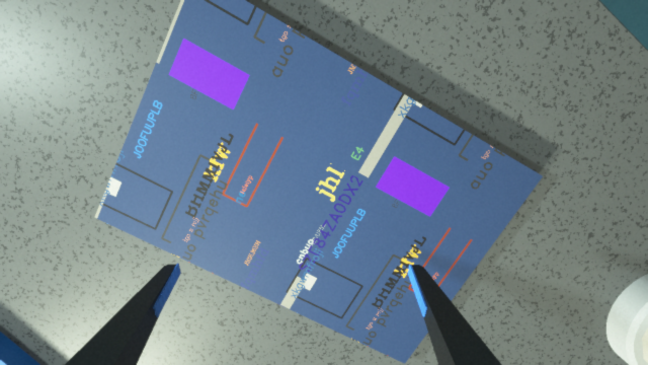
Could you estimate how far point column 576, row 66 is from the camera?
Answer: 0.207 metres
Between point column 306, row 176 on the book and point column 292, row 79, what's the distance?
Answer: 0.061 metres
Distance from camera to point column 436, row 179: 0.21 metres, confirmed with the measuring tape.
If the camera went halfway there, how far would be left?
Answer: 0.105 metres
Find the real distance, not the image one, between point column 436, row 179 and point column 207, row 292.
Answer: 0.184 metres
